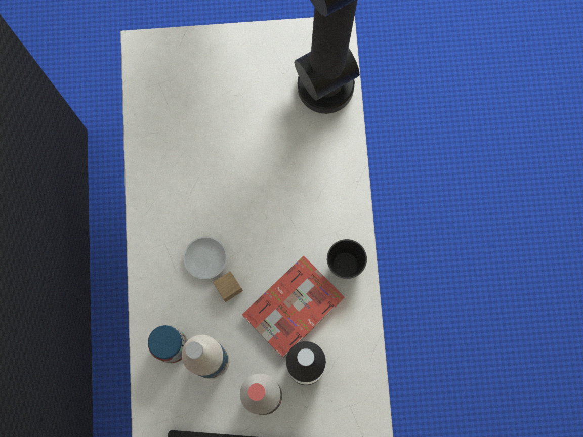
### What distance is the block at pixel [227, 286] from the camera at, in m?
about 1.87m

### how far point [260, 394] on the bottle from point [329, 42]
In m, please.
about 0.66m

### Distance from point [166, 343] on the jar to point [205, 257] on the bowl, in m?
about 0.22m

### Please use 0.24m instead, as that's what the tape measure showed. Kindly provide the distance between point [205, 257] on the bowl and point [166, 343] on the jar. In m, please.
0.24m

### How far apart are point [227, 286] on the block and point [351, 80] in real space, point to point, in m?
about 0.55m

